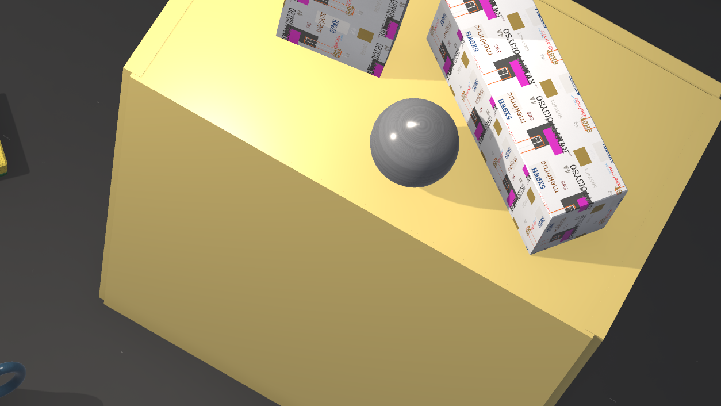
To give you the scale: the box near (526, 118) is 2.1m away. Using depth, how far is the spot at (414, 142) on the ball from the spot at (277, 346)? 0.55m
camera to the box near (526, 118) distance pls The depth is 2.1m.
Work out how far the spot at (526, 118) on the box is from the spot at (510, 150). I get 0.03m.
